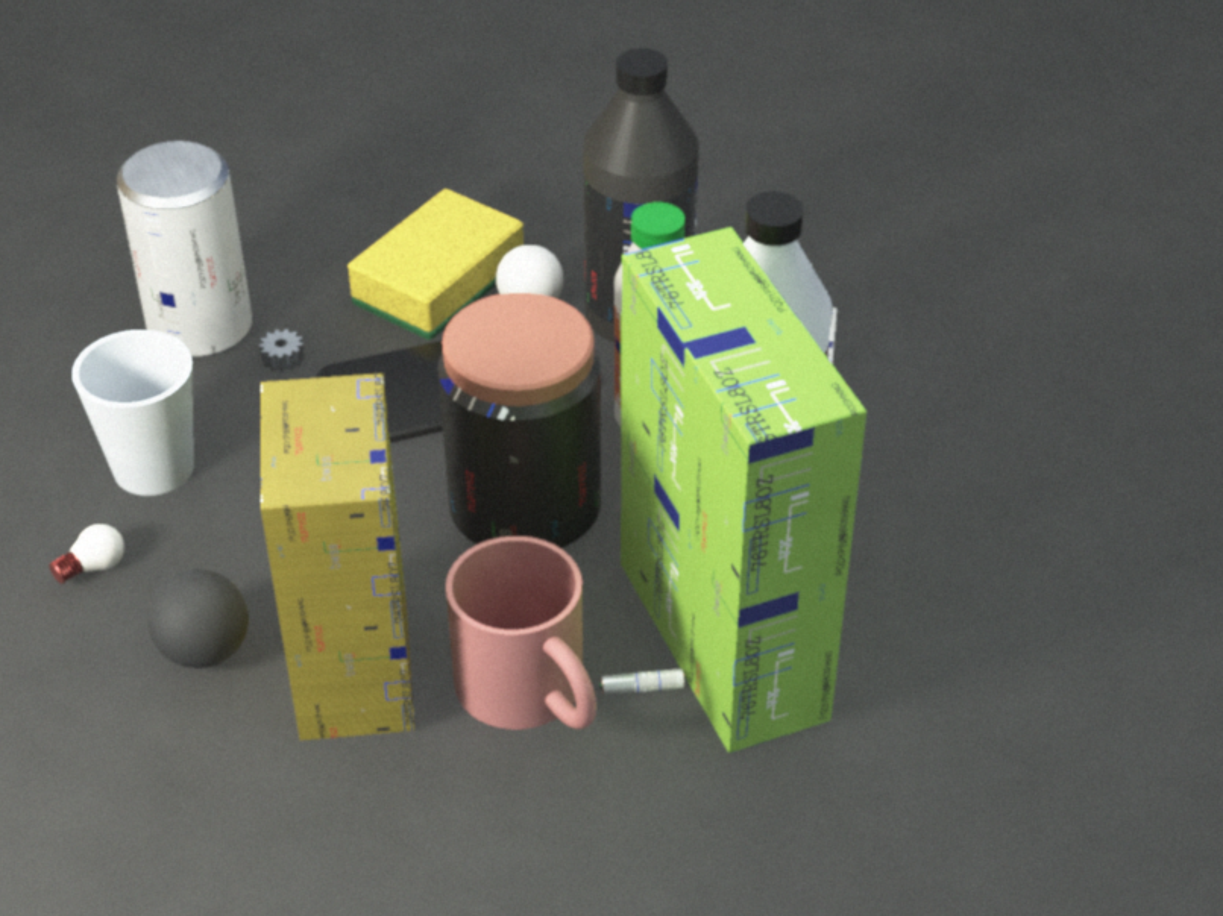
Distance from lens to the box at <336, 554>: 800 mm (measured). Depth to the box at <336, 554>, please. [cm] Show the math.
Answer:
Depth ≈ 80.0 cm (as stated)
So the depth is 80.0 cm.
